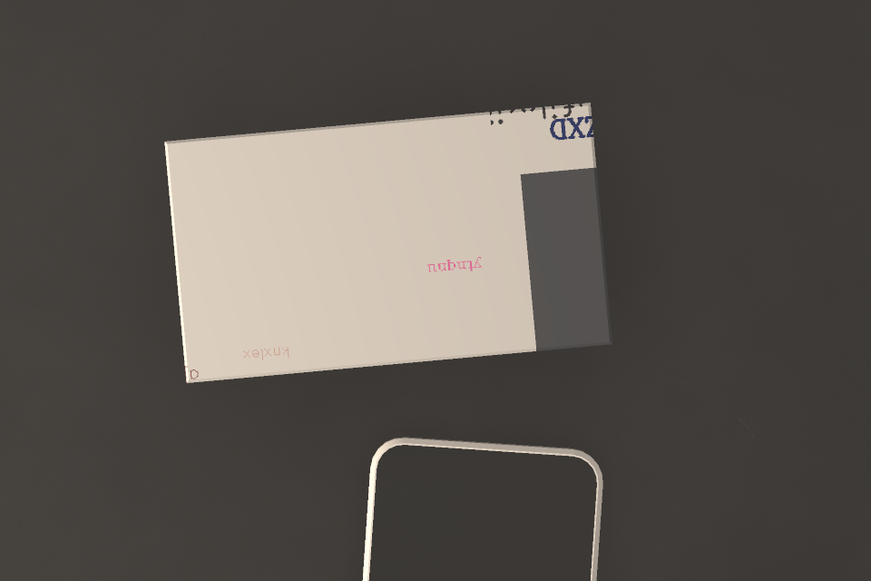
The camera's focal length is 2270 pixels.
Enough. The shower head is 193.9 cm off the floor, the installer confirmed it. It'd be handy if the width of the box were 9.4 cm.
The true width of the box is 6.7 cm.
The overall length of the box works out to 11.9 cm.
